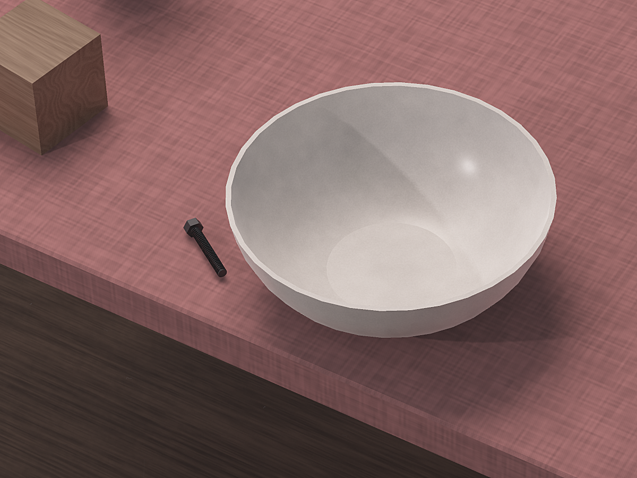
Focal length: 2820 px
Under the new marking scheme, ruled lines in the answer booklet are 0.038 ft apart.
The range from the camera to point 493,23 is 6 ft.
